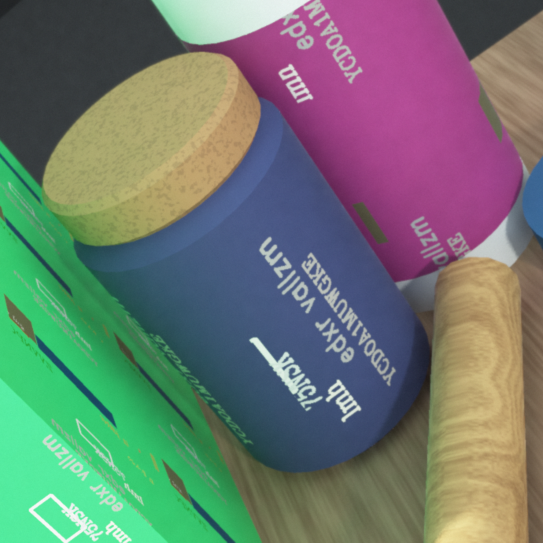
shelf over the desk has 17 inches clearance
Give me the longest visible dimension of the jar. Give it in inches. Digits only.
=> 4.9
